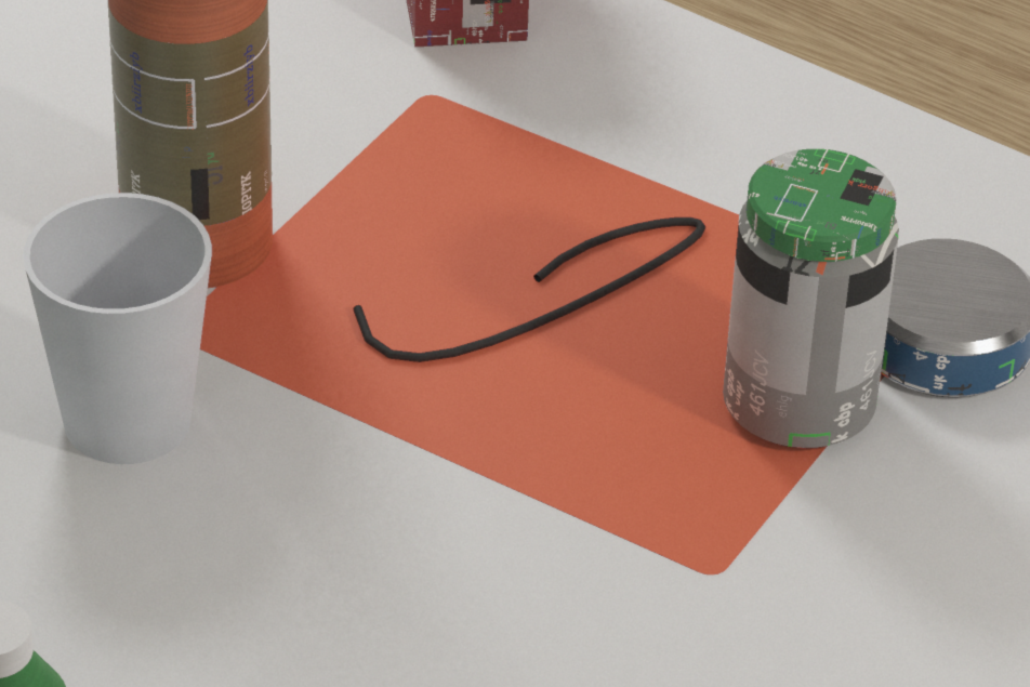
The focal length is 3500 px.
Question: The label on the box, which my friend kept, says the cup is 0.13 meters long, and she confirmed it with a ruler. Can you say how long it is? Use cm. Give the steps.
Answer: True size = 13.0 cm (as stated)
No estimate is needed, so the answer is 13.0 cm.
